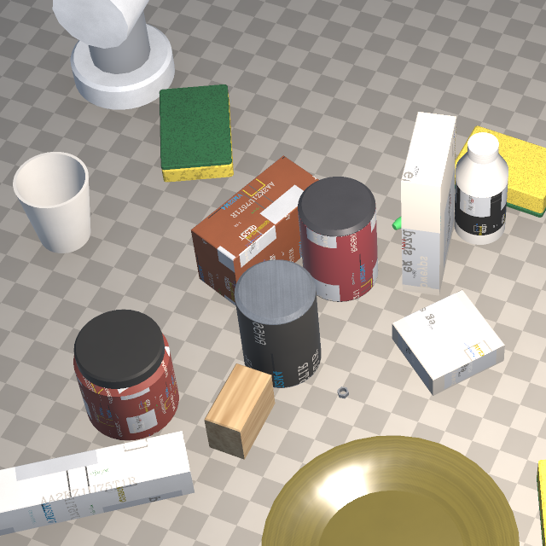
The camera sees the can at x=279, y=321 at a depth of 147 centimeters.
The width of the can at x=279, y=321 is 7 centimeters.
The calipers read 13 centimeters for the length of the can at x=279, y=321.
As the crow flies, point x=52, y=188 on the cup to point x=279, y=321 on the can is 34 centimeters.
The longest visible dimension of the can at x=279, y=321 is 13 centimeters.
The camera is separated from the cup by 171 centimeters.
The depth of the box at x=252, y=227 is 163 centimeters.
